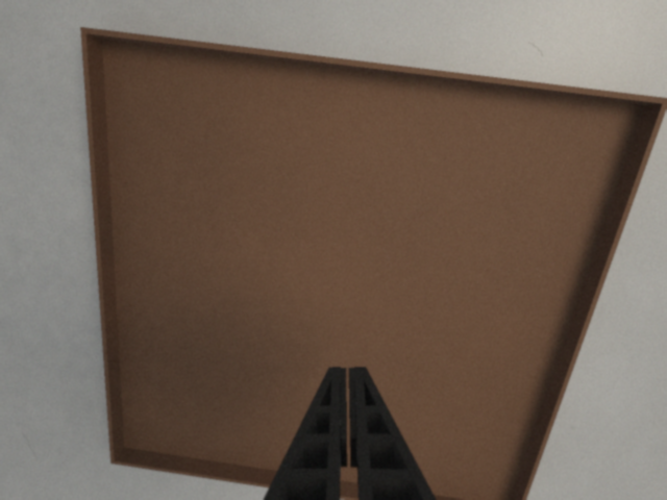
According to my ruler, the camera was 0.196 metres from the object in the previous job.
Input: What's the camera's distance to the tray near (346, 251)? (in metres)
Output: The camera is 0.211 metres from the tray near (346, 251).
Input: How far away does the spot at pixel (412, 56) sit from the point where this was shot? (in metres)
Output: Roughly 0.184 metres.
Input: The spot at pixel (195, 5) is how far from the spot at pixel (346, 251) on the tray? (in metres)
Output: Close to 0.139 metres.
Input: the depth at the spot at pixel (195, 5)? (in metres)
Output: Approximately 0.184 metres.
